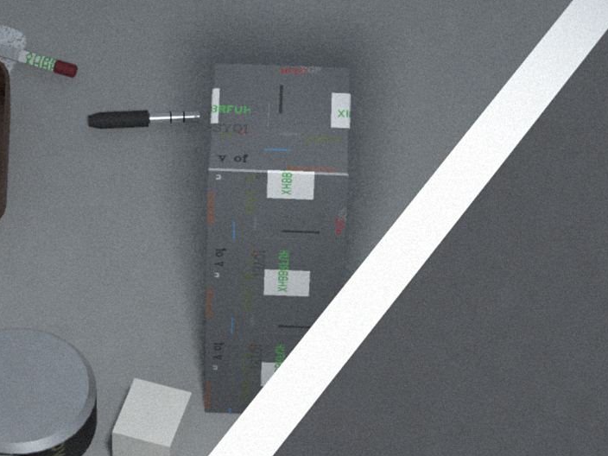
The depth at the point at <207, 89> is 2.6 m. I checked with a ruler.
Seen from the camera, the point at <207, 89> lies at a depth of 2.6 m.
